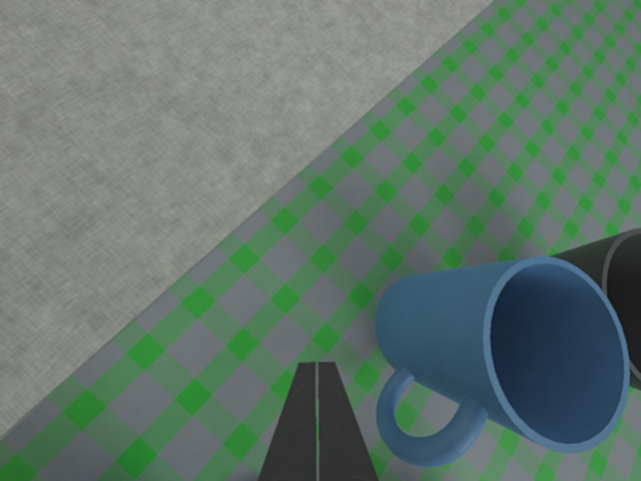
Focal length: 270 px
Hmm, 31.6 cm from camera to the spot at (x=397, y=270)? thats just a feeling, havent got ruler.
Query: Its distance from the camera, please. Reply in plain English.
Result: The spot at (x=397, y=270) sits about 19.9 cm away.
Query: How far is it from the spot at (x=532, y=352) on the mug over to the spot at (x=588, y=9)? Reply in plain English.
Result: Somewhere around 43.7 cm.
